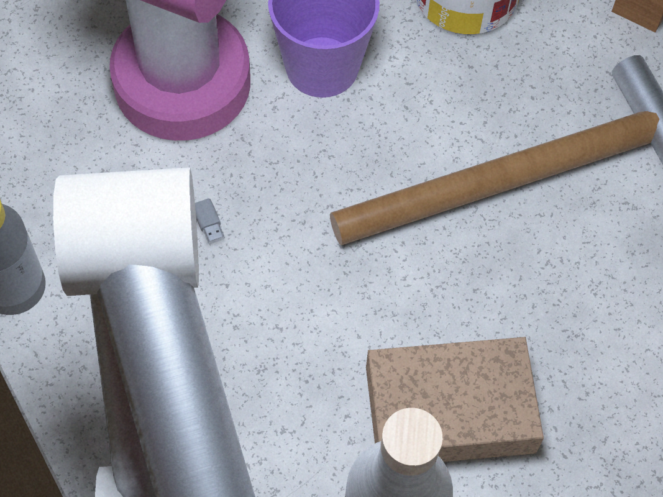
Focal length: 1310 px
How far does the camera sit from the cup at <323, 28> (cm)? 102.8 centimeters
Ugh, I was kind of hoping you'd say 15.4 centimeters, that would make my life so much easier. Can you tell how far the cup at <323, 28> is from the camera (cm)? 102.8 centimeters
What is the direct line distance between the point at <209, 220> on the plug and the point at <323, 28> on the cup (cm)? 18.8 centimeters
